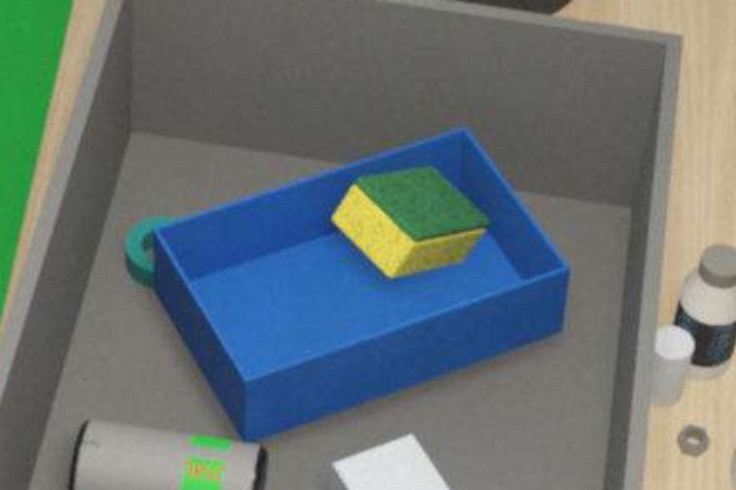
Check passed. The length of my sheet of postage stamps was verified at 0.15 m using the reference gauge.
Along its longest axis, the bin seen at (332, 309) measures 0.25 m.
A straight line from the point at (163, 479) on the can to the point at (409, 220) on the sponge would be 0.24 m long.
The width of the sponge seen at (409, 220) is 0.09 m.
